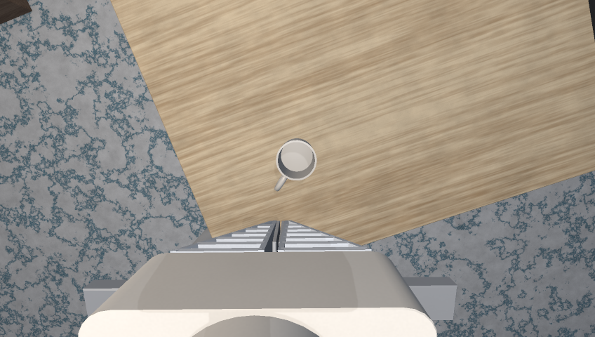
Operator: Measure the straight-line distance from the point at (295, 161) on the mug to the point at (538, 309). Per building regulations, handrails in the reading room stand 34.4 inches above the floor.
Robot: 71.5 inches.
